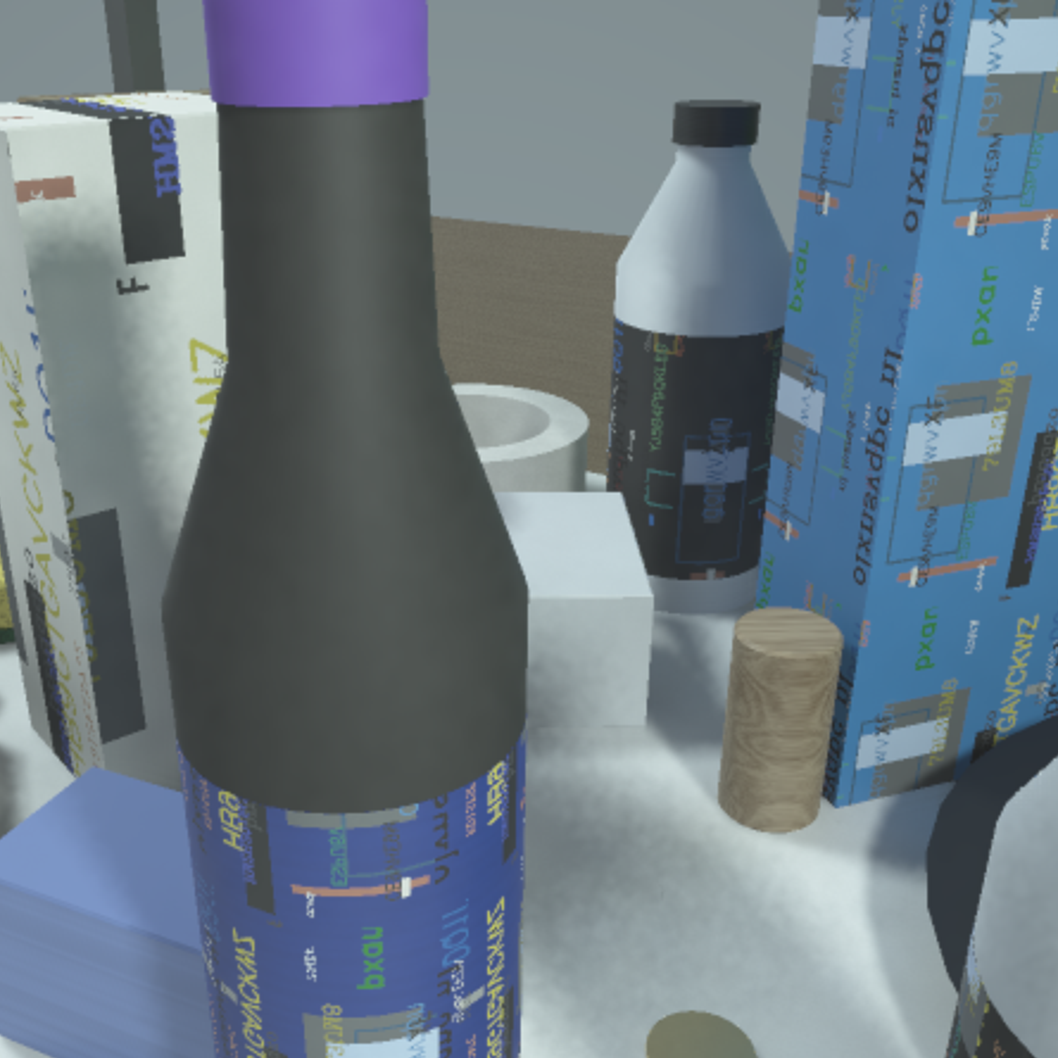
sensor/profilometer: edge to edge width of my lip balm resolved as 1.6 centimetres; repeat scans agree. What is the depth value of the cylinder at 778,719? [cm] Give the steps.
True size ~ 6.6 cm
Edge pixels: (761, 831), (792, 609)
Size in pixels = sqrt((792 - 761)**2 + (831 - 609)**2) = 224 px
Focal length ~ 1250 px
Distance from the camera = focal length * true size / size in pixels = 1250 * 6.6 / 224 = 36.8 cm
